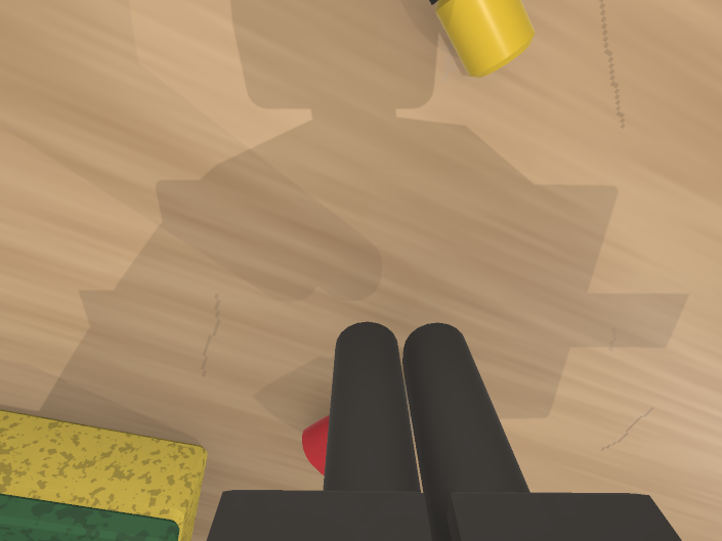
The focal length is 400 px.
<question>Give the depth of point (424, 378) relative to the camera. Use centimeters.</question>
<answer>7</answer>
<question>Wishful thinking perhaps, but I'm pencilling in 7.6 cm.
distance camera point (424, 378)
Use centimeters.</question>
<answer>7</answer>
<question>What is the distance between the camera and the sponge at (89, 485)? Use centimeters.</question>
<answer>9.6</answer>
